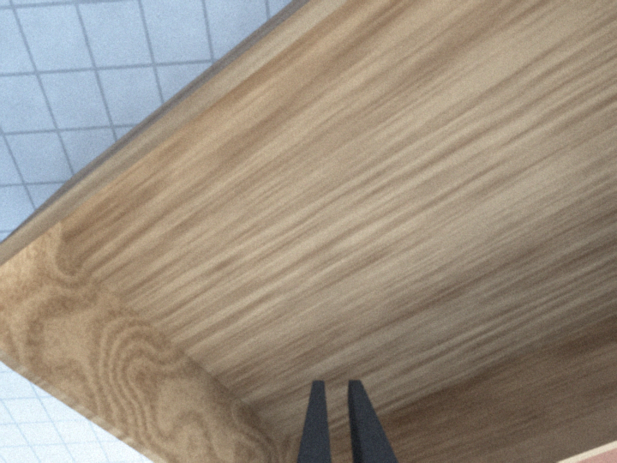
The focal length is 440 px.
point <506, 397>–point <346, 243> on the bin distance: 109mm
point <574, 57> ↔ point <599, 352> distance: 129mm
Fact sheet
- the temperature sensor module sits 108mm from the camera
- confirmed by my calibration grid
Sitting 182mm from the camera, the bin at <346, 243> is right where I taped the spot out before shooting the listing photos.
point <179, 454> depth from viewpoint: 177mm
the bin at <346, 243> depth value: 182mm
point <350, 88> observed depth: 150mm
